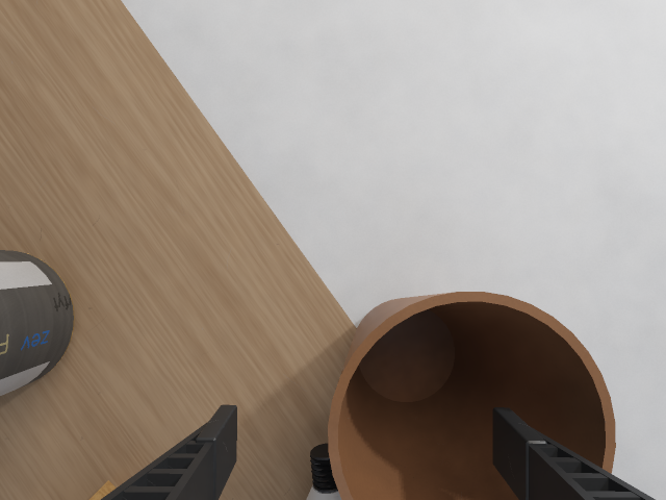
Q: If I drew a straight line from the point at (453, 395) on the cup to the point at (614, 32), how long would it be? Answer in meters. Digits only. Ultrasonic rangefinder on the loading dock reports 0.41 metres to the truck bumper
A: 0.22
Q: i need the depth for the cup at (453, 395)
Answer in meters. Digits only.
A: 0.21
